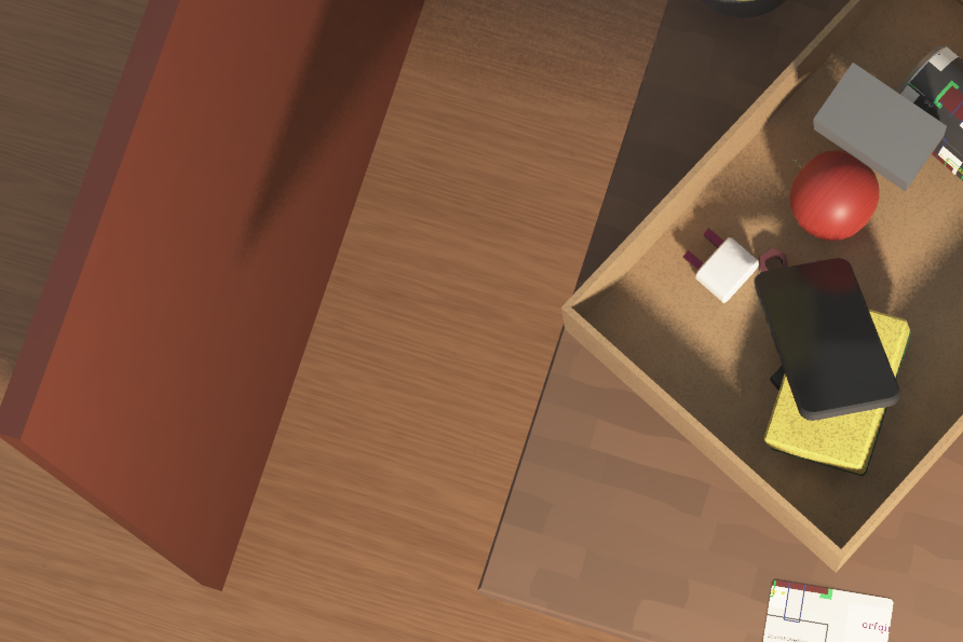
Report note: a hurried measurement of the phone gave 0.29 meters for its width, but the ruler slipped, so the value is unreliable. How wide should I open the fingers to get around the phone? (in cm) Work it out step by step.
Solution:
Distance from the camera ≈ 199.2 cm
Edges: (778, 356), (872, 322)
Size in pixels = √((872 - 778)² + (356 - 322)²) = 100 px
Focal length ≈ 2890 px
Physical size = distance from the camera · size in pixels / focal length = 199.2 · 100 / 2890 = 6.9 cm
